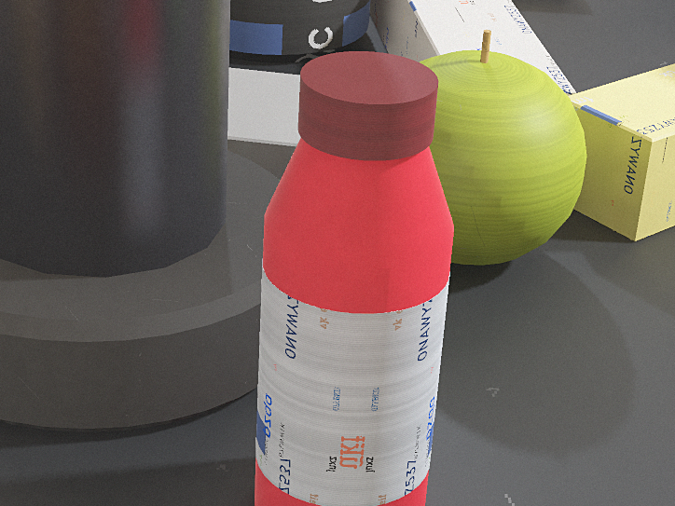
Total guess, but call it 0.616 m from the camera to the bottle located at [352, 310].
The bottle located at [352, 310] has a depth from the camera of 0.334 m.
